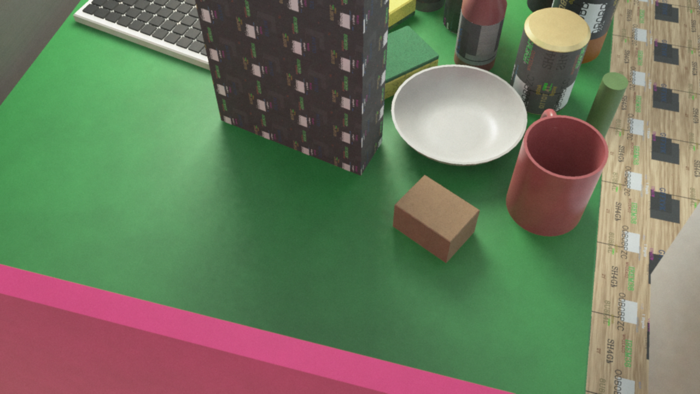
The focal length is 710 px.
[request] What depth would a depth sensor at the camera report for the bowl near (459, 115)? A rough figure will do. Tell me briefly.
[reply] Around 86 cm.
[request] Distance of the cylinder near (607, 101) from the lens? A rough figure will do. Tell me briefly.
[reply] 79 cm or so.
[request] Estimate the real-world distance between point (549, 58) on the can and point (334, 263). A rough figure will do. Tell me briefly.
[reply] Just about 33 cm.
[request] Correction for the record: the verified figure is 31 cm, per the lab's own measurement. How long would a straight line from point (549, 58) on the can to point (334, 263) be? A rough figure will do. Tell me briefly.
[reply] Straight line: 31 cm.
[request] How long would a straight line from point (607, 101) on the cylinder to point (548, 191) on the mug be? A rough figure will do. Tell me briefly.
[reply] 15 cm
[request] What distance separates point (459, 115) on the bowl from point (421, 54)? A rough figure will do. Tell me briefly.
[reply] Straight line: 9 cm.
